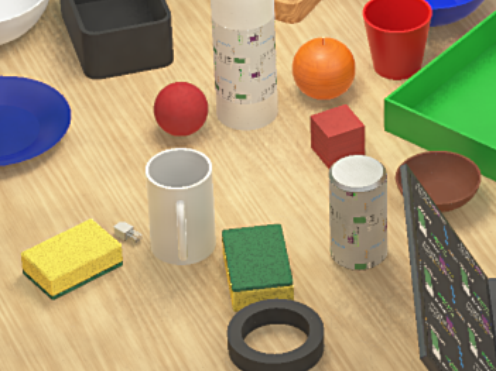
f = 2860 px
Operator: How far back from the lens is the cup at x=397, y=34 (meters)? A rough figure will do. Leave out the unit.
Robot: 3.5
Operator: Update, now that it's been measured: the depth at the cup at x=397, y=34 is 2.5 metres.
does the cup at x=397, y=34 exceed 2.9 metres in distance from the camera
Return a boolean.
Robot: False
